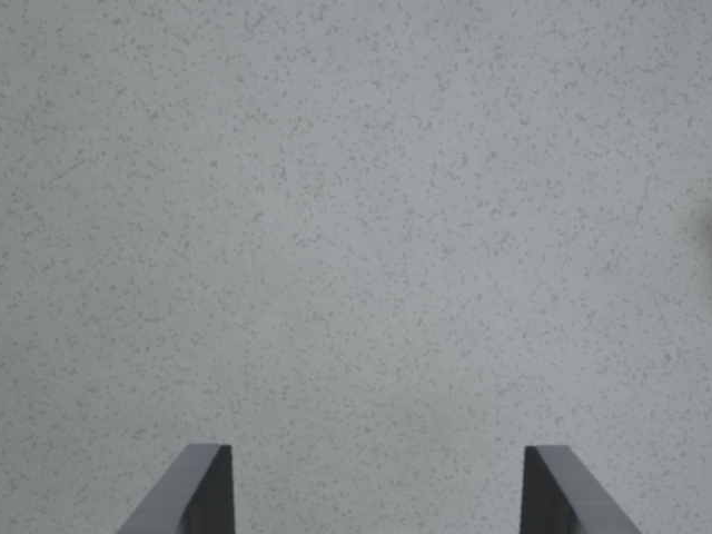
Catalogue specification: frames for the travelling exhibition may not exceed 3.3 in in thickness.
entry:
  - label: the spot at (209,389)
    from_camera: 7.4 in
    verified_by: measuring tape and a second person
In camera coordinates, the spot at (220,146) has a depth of 6.8 in.
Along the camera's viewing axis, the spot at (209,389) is 7.4 in out.
